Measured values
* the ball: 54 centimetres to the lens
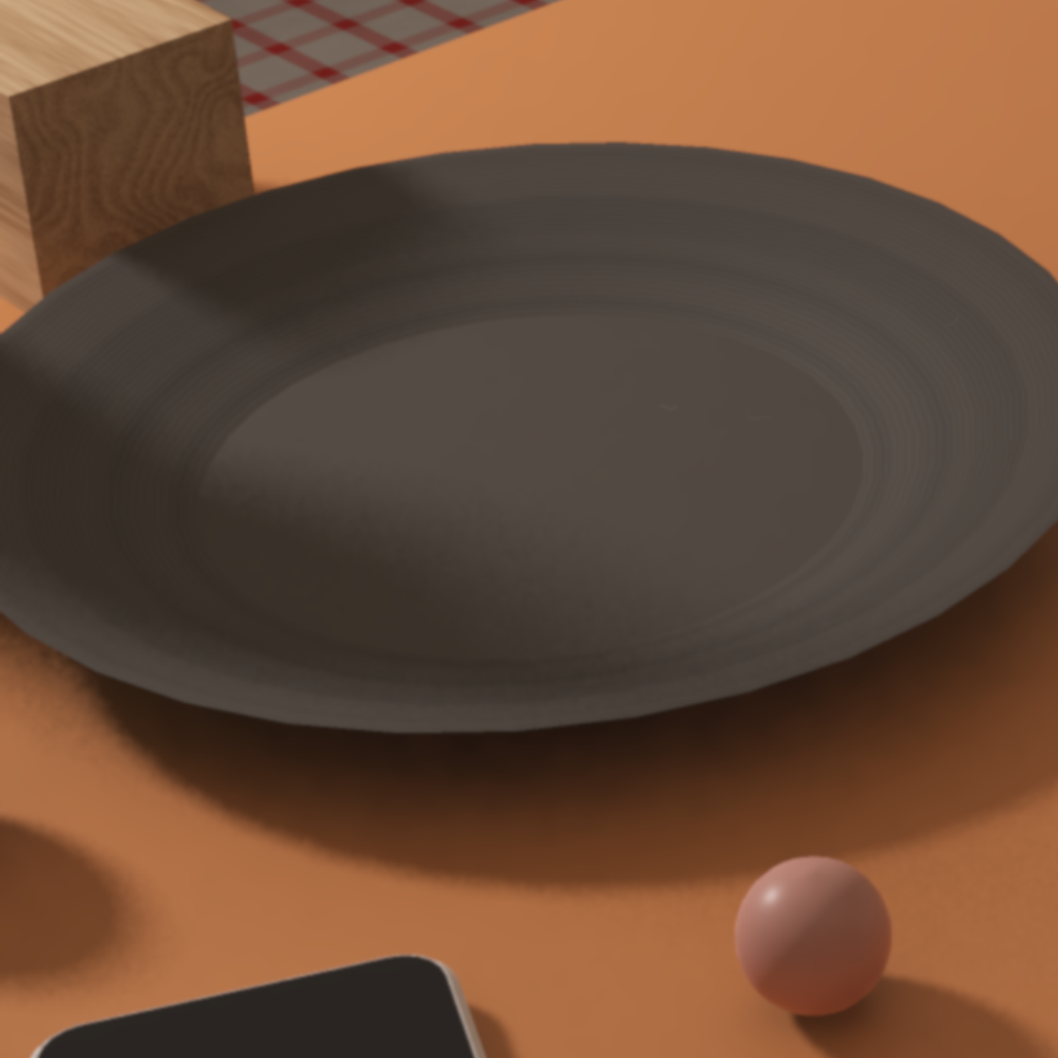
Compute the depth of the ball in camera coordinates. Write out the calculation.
Distance from the camera ~ 54.0 cm, as given
There's nothing to calculate: the depth is 54.0 cm.
